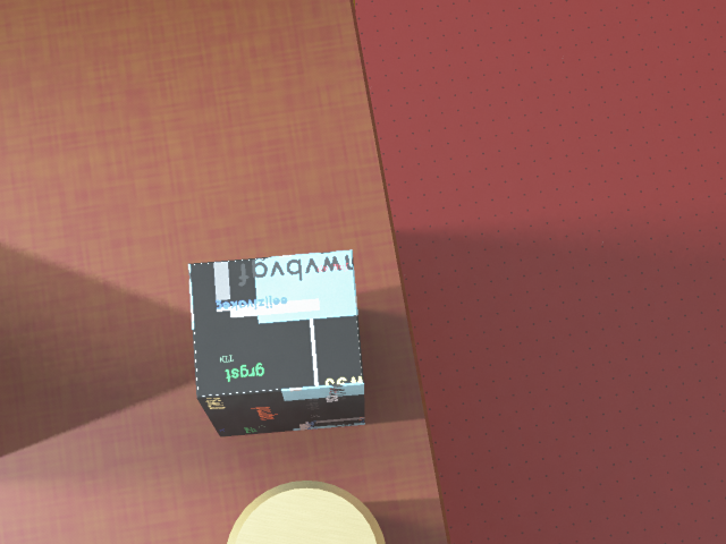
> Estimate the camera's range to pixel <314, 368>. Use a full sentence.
The z-distance from the camera to pixel <314, 368> is 75.4 cm.
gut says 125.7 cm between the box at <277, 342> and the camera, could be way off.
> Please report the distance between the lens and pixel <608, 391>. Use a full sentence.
In camera coordinates, pixel <608, 391> has a depth of 166.4 cm.
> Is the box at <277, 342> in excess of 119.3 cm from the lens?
nope
